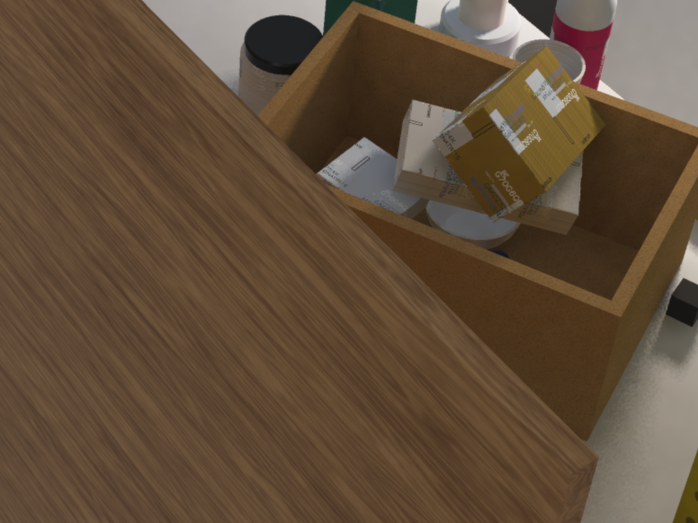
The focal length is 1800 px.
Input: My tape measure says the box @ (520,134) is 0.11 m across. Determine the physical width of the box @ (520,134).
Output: 0.11 m.
